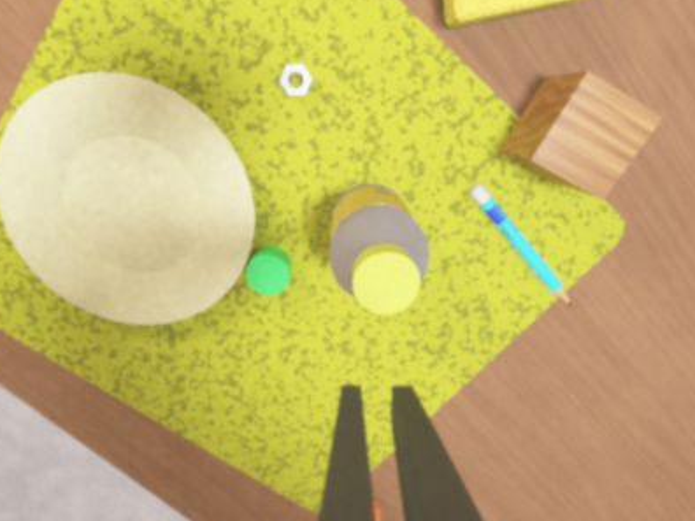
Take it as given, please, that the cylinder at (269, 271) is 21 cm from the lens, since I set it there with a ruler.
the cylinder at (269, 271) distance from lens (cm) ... 21
